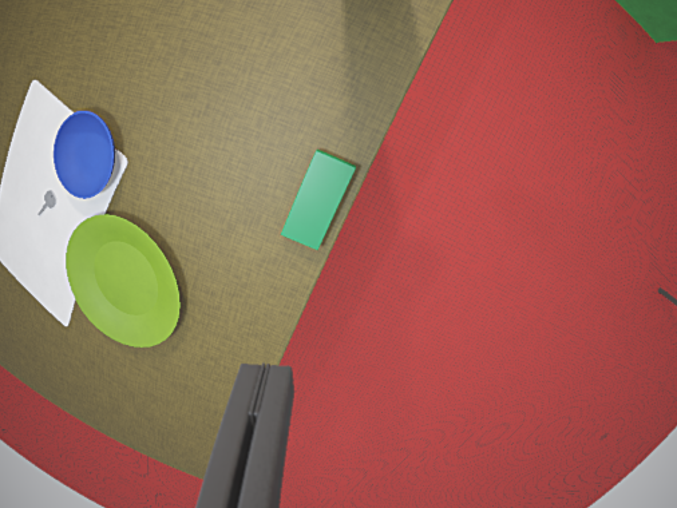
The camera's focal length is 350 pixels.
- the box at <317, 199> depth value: 37 cm
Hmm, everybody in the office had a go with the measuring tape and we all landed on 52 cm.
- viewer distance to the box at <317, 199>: 52 cm
